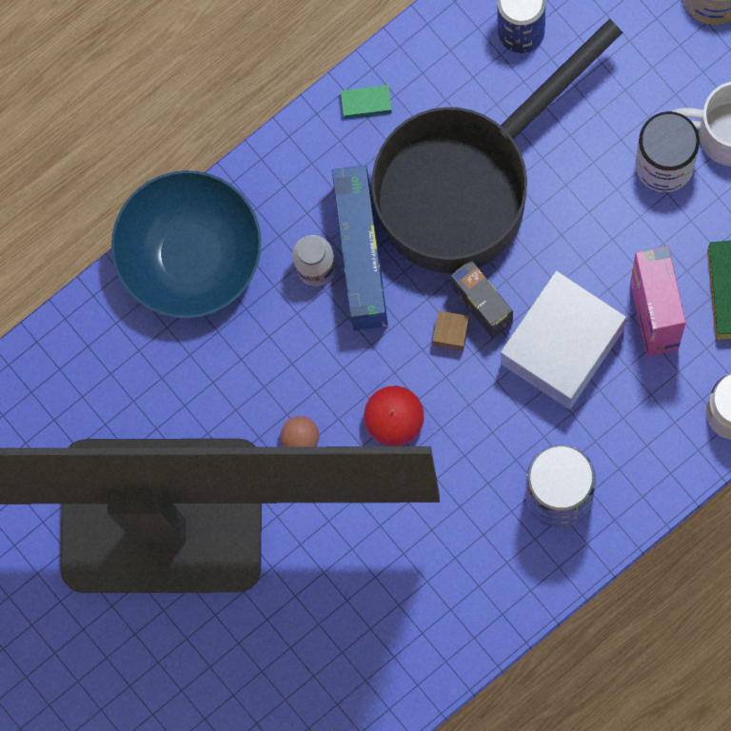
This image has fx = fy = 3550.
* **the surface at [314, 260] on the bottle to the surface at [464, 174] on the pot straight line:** 0.22 metres
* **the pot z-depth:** 3.97 metres
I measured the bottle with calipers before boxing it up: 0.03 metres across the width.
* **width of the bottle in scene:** 0.03 metres
